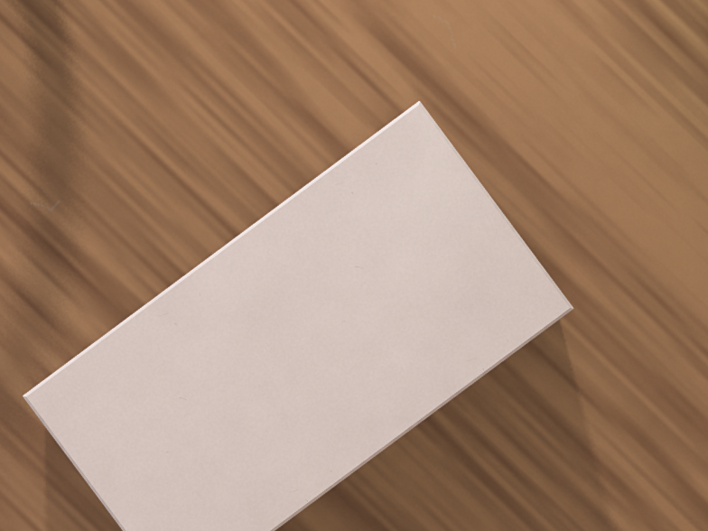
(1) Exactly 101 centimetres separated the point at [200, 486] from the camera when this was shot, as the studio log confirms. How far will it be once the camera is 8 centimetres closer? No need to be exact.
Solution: 93 centimetres
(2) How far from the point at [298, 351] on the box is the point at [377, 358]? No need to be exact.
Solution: 2 centimetres
